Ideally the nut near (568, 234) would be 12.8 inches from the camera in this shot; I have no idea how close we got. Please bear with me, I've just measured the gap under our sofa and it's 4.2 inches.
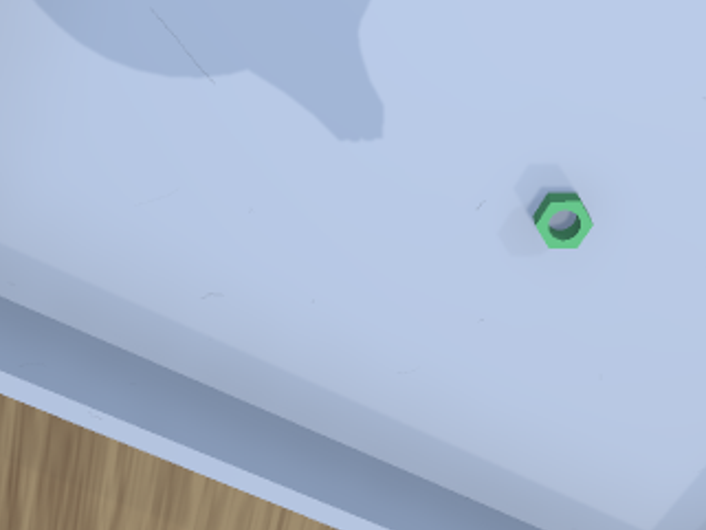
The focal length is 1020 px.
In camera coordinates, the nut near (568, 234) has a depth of 10.2 inches.
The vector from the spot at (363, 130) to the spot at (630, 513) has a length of 5.7 inches.
